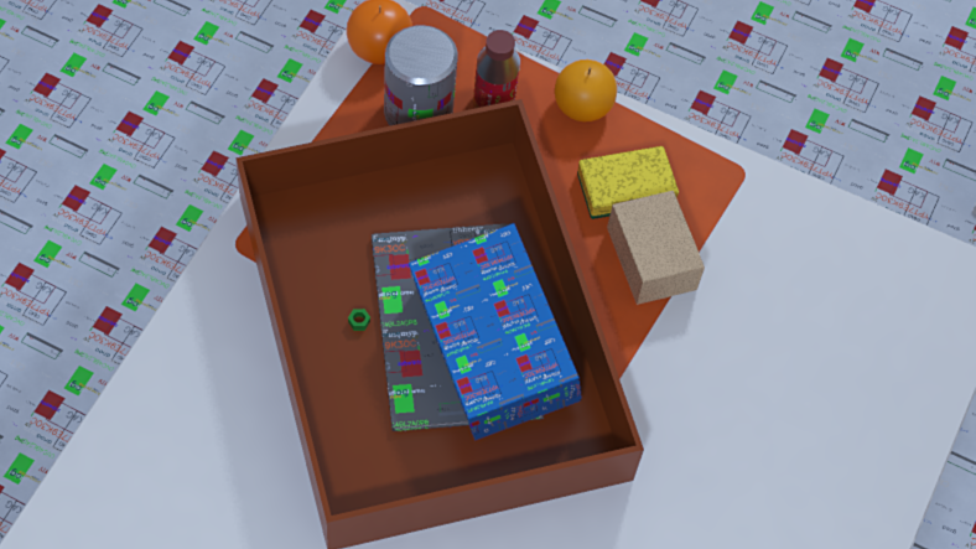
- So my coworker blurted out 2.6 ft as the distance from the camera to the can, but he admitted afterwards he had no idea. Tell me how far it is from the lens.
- 6 ft.
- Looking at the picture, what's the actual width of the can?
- 0.2 ft.
